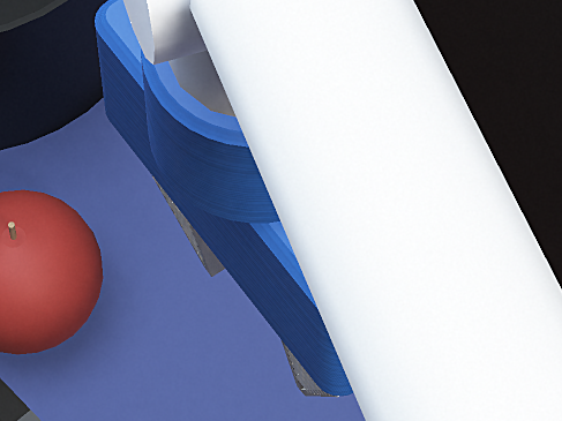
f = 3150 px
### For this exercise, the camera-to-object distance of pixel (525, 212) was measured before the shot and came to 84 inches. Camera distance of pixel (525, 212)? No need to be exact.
Using the given value, 84 inches.

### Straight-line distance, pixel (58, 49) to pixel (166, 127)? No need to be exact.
Straight line: 16 inches.

